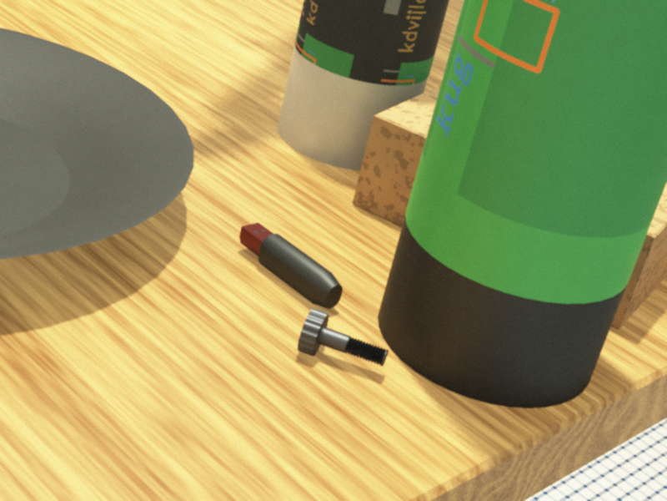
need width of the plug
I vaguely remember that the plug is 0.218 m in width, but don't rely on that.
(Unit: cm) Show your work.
Distance from the camera: about 41.7 cm
Edge pixels: (279, 278), (300, 250)
Size in the image = sqrt((300 - 279)^2 + (278 - 250)^2) = 35 px
Focal length: about 1210 px
Actual size = distance from the camera * size in the image / focal length = 41.7 * 35 / 1210 = 1.2 cm
